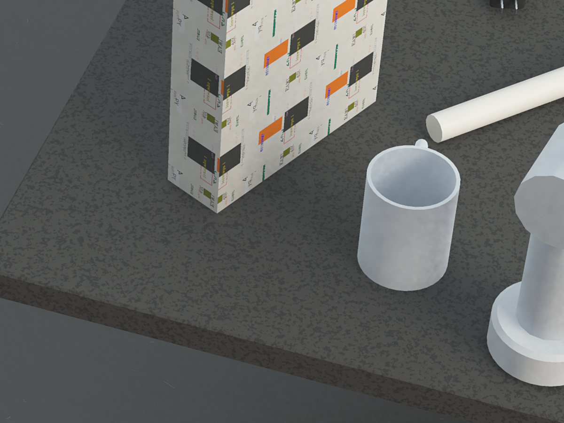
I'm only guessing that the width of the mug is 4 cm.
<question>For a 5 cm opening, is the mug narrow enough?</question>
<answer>nope</answer>
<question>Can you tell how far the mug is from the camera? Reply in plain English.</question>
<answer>172 cm, roughly.</answer>
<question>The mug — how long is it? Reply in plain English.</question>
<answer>Probably 12 cm.</answer>
